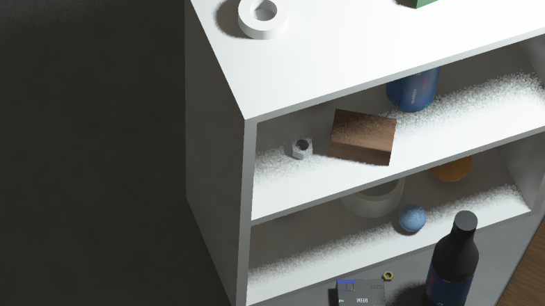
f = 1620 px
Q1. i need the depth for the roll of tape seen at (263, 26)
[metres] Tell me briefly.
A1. The distance between the lens and the roll of tape seen at (263, 26) is 1.89m.

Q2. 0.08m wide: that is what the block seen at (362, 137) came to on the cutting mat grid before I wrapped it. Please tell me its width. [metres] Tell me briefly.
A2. Width-wise, the block seen at (362, 137) comes in at 0.08m.

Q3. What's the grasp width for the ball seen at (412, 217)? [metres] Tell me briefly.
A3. Width-wise, the ball seen at (412, 217) comes in at 0.04m.

